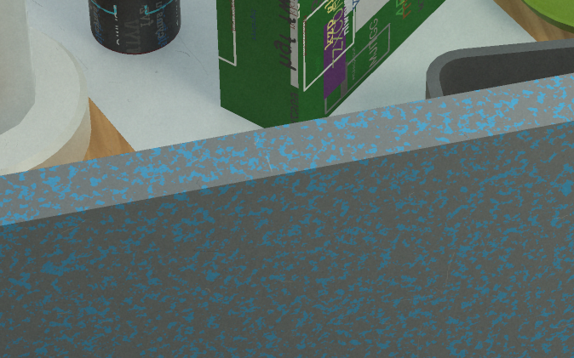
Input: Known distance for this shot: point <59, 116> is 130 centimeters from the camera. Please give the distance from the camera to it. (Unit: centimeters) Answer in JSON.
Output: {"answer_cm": 130}
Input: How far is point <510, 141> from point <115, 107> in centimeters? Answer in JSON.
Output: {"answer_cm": 66}
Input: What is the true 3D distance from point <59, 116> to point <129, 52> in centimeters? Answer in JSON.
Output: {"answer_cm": 9}
